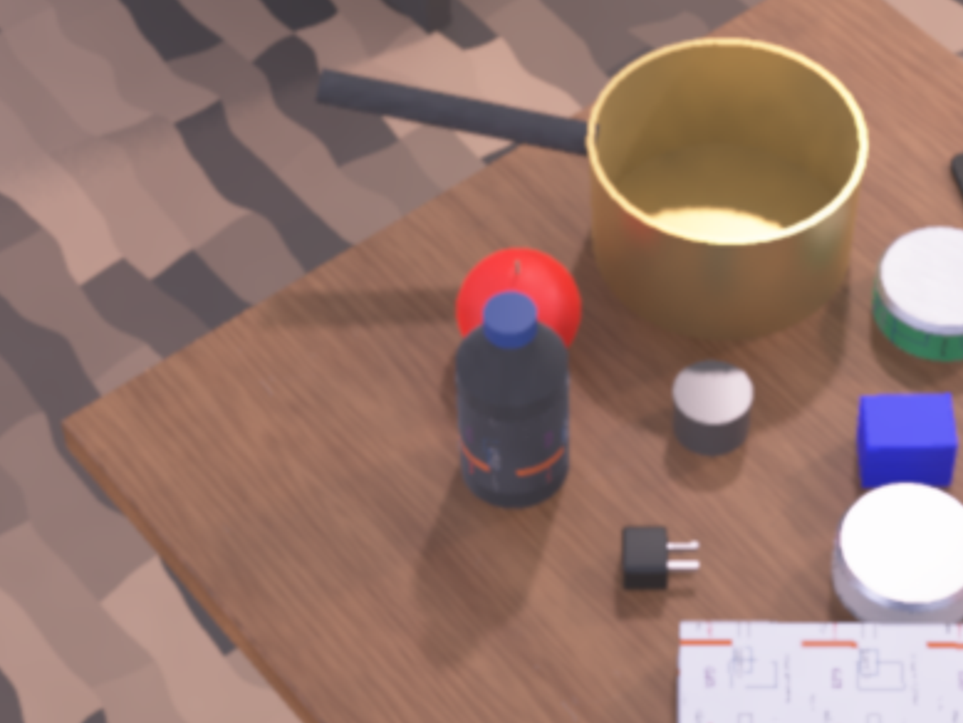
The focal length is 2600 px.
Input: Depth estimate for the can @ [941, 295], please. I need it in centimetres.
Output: 158 cm.
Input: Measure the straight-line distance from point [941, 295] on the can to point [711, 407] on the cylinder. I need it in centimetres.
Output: 16 cm.
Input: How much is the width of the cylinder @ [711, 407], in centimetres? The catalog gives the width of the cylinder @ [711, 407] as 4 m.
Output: 4 m can't be right. It looks like about 4 cm.
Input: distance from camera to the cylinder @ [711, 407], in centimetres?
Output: 152 cm.
